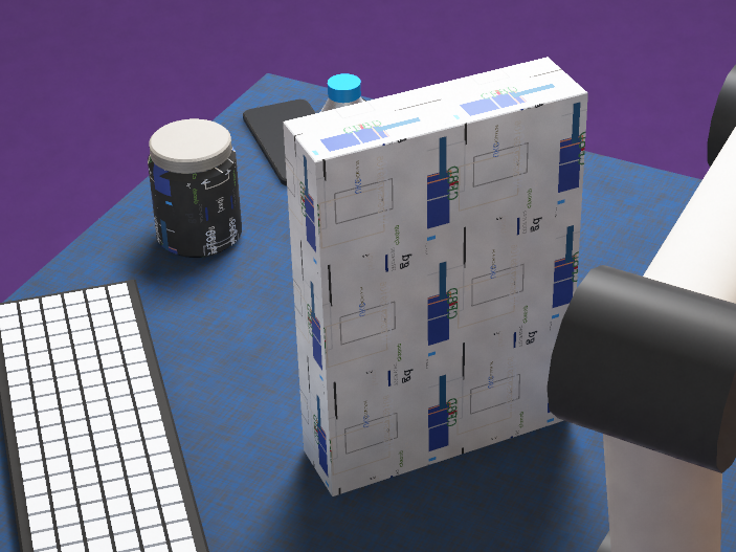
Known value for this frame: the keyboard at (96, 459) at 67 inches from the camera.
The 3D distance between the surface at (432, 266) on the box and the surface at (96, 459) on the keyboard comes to 16.3 inches.
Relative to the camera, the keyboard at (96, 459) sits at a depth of 67 inches.
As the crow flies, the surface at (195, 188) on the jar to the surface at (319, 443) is 16.5 inches.
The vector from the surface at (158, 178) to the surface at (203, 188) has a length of 2.2 inches.
